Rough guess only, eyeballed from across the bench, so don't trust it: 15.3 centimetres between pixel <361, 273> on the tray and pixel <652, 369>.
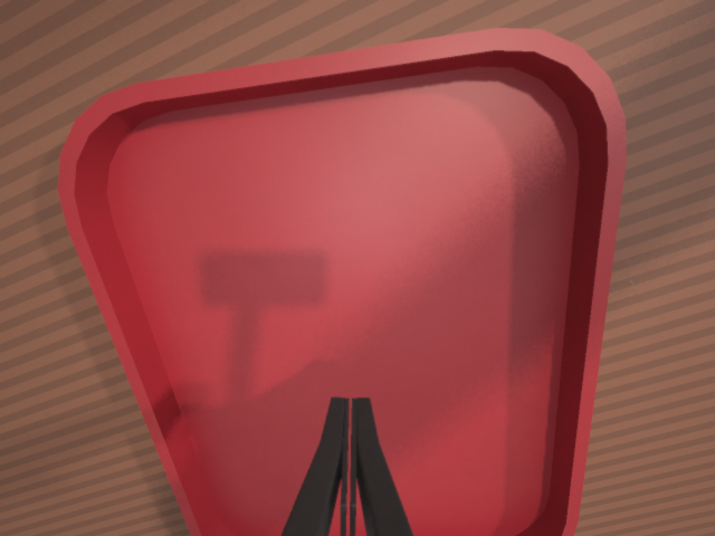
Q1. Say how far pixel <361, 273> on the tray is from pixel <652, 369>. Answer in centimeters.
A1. 17

